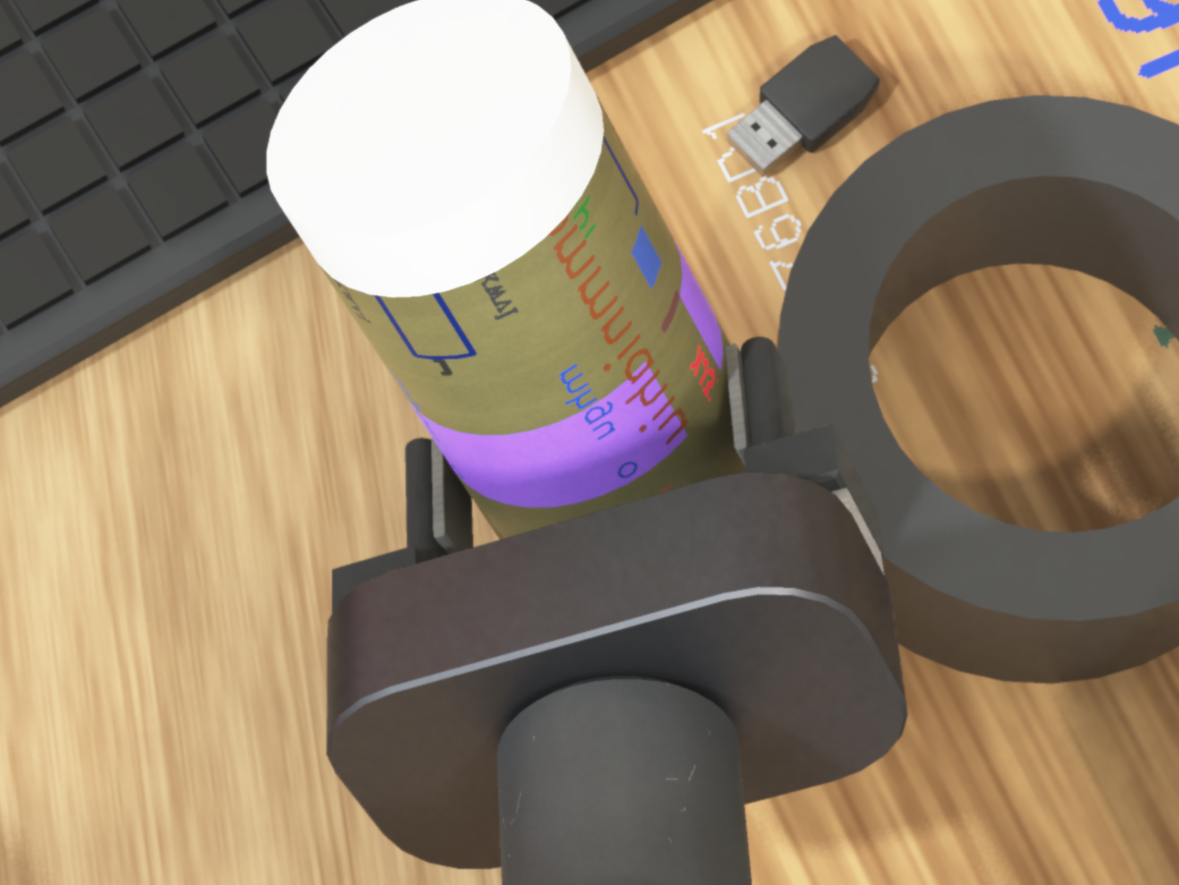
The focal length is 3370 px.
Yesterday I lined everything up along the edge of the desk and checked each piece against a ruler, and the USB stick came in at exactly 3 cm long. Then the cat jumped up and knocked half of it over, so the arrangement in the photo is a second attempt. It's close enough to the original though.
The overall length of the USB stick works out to 3 cm.
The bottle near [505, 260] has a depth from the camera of 49 cm.
